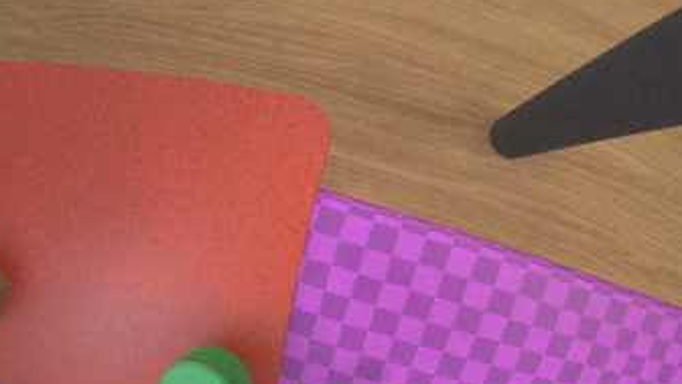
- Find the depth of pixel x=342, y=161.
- 85.6 cm
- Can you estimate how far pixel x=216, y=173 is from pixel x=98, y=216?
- 6.4 cm
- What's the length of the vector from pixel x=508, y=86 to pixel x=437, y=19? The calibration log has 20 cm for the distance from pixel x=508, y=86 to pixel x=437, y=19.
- 20 cm
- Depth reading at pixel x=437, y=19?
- 83.1 cm
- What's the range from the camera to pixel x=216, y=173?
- 17.2 cm
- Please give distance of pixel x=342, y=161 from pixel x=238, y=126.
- 68.9 cm
